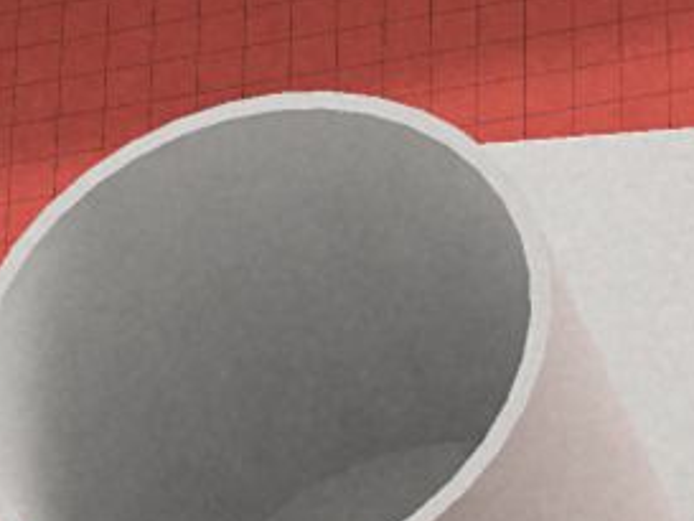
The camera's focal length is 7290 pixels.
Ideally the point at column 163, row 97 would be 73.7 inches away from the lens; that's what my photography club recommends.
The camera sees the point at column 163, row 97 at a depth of 57.1 inches.
